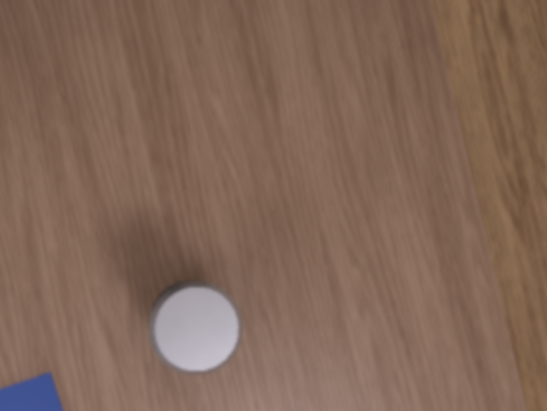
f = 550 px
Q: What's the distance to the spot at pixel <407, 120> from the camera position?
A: 55.7 cm
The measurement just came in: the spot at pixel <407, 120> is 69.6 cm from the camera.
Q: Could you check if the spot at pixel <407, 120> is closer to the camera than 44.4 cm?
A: No
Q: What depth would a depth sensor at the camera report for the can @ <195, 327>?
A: 46 cm
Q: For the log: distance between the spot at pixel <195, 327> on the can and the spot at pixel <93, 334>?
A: 18.6 cm
